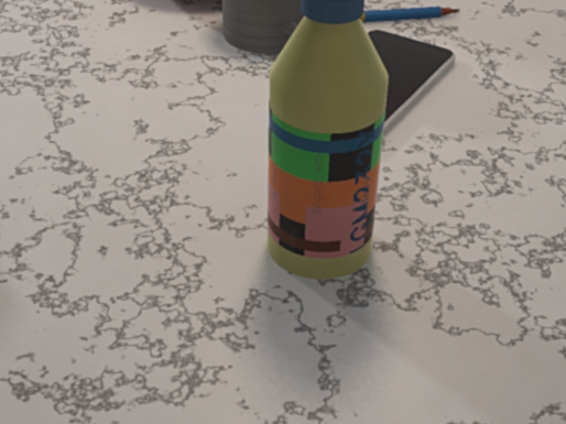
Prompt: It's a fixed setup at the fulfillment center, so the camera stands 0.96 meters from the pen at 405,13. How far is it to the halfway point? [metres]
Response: 0.48

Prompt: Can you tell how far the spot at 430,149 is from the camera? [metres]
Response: 0.78

